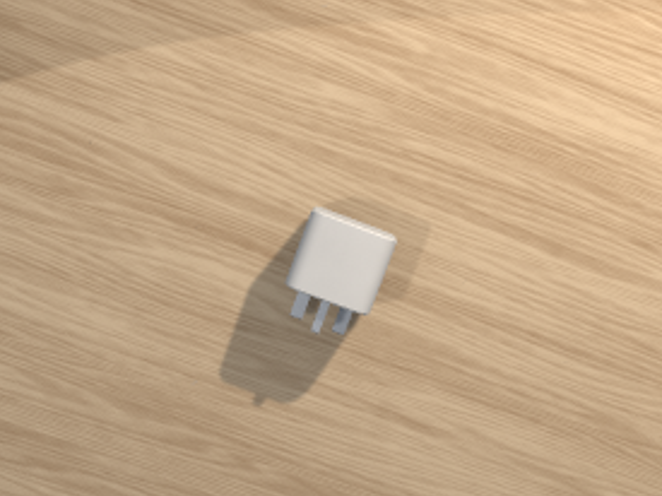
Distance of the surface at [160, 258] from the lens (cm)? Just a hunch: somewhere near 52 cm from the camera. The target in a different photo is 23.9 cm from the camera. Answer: 45.4cm
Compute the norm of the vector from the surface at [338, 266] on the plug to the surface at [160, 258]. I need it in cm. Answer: 9.7cm
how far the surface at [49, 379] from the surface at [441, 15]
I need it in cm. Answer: 26.6cm
